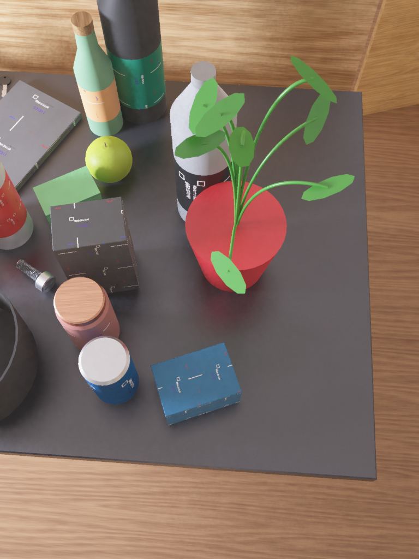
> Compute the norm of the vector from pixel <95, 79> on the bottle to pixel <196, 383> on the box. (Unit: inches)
19.2 in
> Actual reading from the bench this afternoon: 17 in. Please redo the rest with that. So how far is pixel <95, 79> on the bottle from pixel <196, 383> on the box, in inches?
17 in
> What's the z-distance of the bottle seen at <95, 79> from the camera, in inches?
32.5 in
